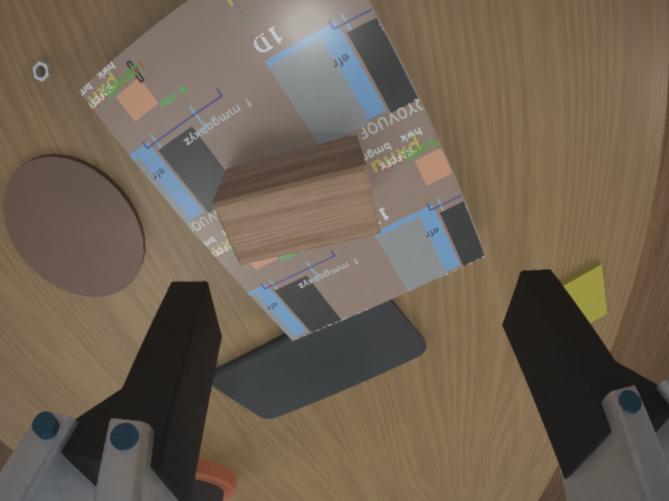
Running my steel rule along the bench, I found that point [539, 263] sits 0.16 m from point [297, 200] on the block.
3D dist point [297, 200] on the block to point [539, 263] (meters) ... 0.16
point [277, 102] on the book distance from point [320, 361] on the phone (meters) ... 0.16
